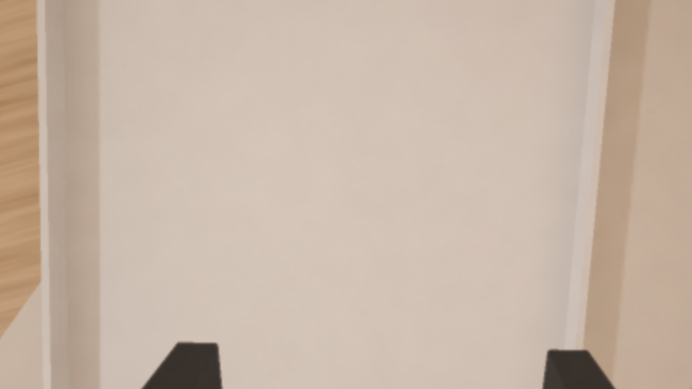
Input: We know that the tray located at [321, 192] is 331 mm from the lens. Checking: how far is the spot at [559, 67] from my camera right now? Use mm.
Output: 314 mm
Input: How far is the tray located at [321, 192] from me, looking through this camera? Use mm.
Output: 331 mm
